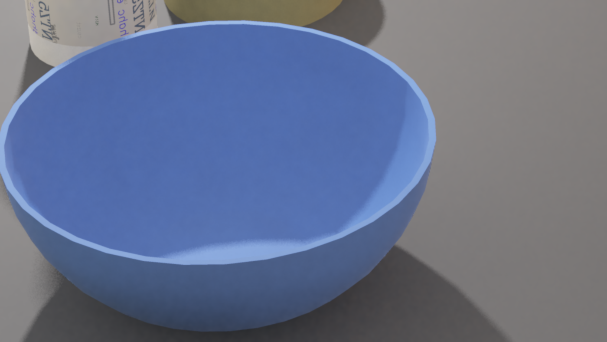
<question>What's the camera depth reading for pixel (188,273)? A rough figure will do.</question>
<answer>86 centimetres.</answer>
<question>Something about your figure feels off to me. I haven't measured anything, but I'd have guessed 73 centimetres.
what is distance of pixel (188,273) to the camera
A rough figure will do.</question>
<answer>86 centimetres.</answer>
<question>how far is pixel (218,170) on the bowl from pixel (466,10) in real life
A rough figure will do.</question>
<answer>21 centimetres.</answer>
